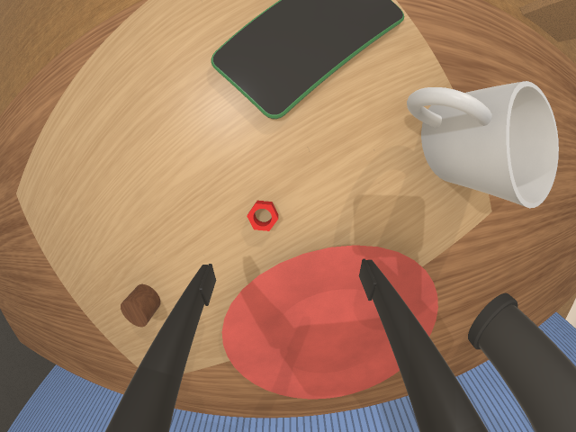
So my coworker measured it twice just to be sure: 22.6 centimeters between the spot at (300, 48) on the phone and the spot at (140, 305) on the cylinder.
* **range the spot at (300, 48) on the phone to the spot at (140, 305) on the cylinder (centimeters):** 22.6
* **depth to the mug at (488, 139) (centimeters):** 7.8
